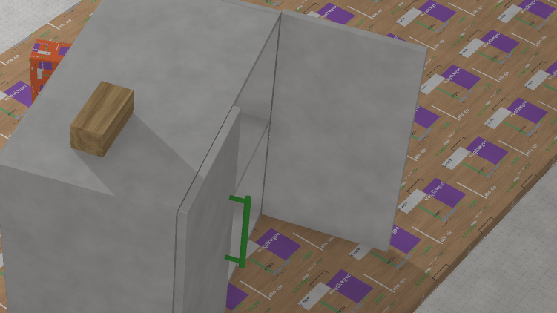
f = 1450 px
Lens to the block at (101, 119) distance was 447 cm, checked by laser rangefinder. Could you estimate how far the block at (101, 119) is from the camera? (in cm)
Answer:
447 cm
